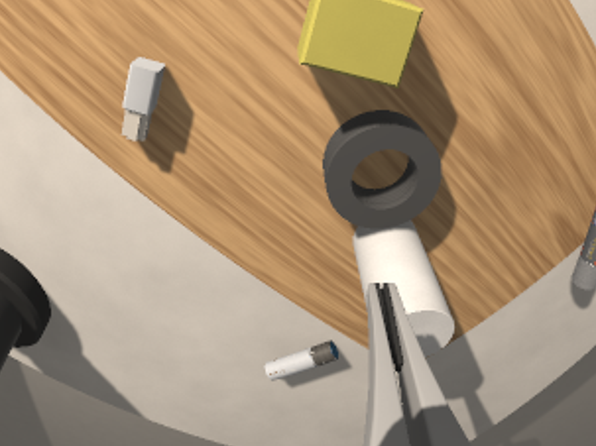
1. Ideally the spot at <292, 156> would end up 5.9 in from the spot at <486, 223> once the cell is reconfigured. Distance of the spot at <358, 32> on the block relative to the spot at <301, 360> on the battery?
~8.5 in.
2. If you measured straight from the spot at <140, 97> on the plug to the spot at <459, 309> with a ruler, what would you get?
~9.3 in.
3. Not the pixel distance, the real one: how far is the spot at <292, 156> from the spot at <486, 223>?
~4.8 in.
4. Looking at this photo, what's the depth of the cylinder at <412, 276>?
~7.5 in.
